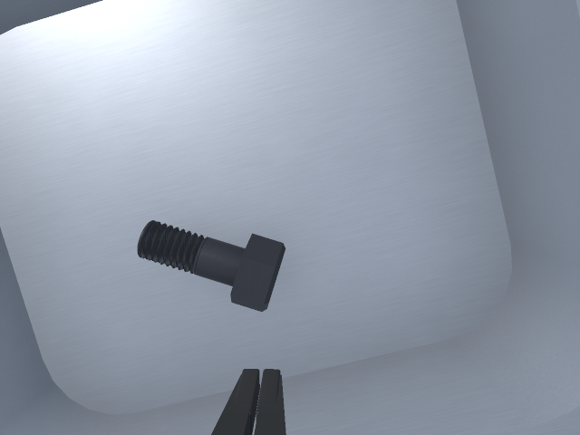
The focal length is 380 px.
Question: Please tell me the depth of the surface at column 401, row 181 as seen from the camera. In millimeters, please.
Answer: 157 millimetres.

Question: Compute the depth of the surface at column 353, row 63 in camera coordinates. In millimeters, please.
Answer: 154 millimetres.

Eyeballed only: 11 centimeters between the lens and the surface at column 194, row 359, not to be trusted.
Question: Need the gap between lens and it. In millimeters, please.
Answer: 167 millimetres.

